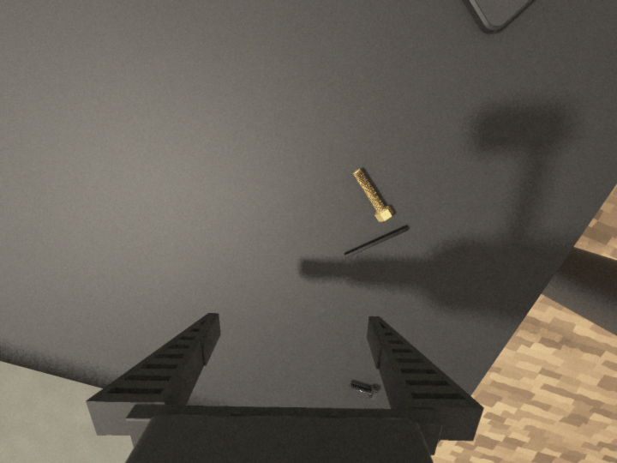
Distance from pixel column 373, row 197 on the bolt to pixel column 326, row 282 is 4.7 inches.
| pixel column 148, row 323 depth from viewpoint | 13 inches |
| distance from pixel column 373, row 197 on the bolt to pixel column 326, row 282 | 4.7 inches |
